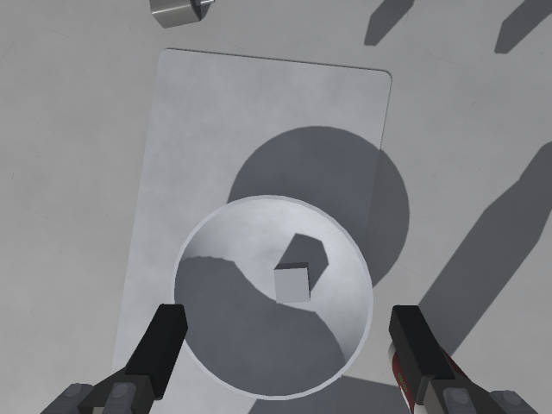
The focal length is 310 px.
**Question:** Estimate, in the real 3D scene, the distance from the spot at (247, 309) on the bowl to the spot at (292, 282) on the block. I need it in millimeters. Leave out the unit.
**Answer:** 58

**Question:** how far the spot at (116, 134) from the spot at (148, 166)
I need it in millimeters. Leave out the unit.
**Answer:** 45

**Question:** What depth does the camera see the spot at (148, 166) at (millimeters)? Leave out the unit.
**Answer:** 286

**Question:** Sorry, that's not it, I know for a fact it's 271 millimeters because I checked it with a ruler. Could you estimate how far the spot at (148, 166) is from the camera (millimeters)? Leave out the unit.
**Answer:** 271

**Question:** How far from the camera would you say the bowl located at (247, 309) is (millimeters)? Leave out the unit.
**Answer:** 255

